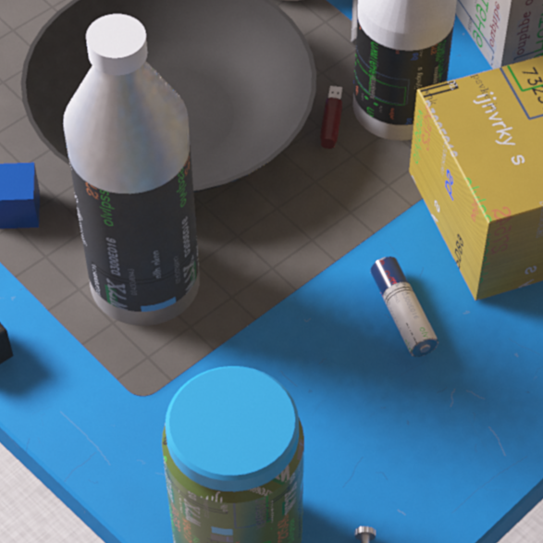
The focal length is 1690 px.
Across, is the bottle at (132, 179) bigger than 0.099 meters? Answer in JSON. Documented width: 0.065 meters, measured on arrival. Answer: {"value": false}
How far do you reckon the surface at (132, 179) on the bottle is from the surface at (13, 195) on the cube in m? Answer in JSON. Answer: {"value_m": 0.159}
